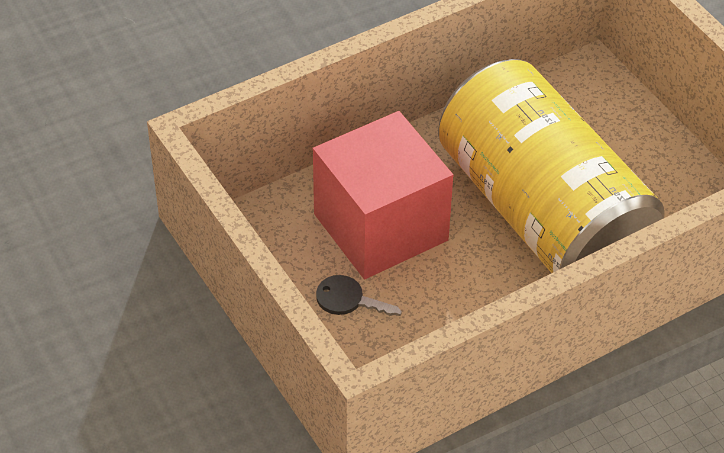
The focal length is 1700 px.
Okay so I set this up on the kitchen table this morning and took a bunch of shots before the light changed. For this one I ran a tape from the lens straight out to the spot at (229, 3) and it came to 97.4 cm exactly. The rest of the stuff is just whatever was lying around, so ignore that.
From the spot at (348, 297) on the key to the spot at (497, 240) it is 8.5 cm.
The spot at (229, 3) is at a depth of 97.4 cm.
